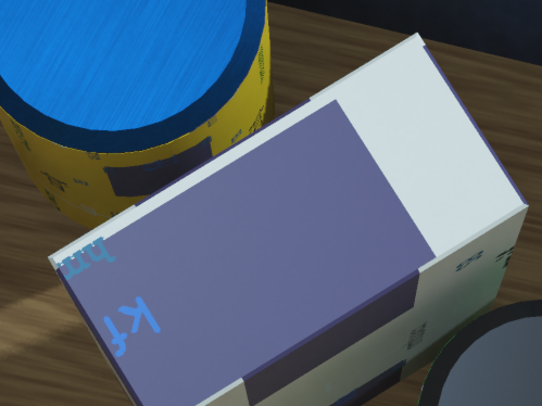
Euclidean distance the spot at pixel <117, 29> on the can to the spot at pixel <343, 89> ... 3.1in.
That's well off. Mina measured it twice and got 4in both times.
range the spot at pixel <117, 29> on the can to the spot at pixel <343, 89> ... 4in.
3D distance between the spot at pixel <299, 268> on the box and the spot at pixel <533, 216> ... 9.8in.
